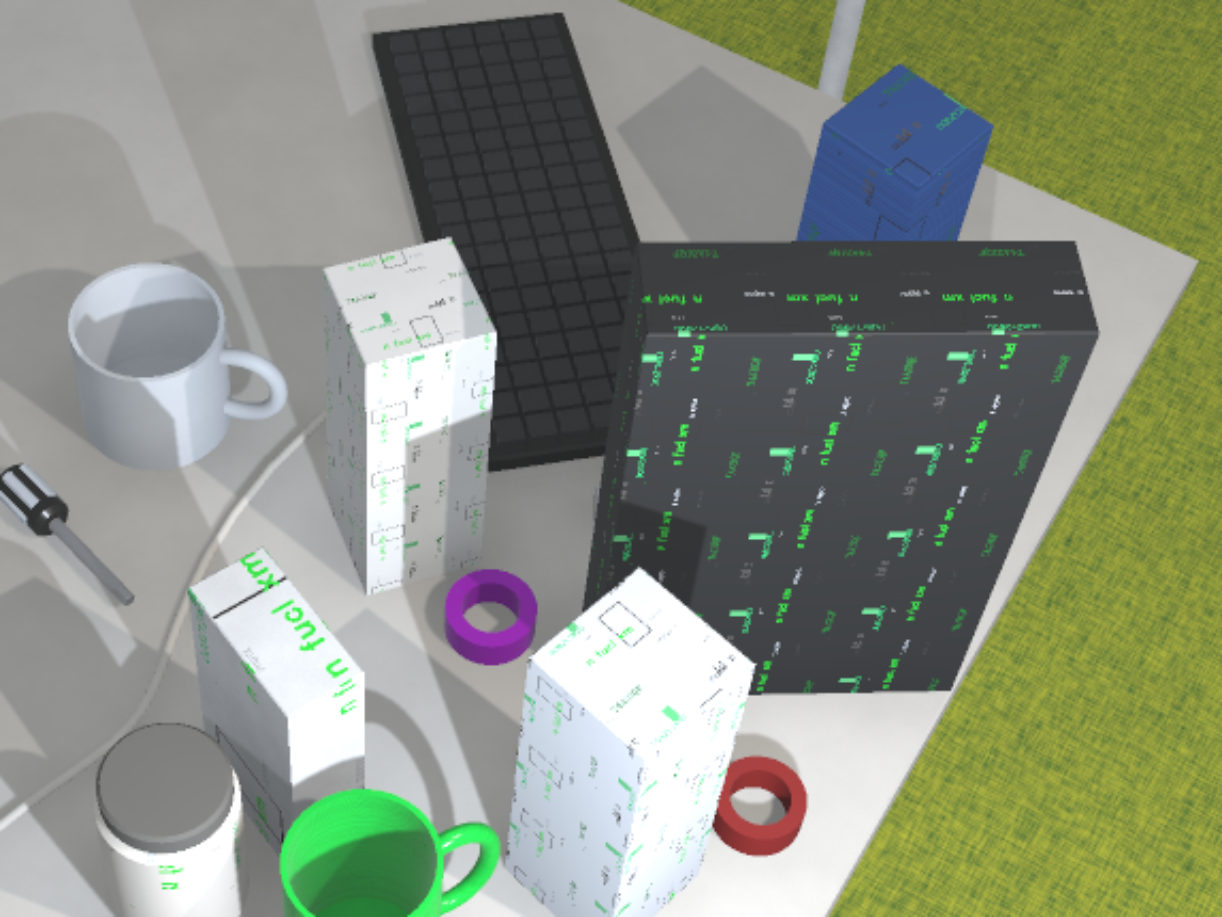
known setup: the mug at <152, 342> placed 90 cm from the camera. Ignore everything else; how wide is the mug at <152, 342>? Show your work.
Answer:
Distance from the camera = 90.0 cm (from the question)
Edge pixels: (81, 407), (225, 323)
Apparent size = √((225 - 81)² + (407 - 323)²) = 167 px
Focal length ≈ 2230 px
Physical size = distance from the camera · apparent size / focal length = 90.0 · 167 / 2230 = 6.7 cm
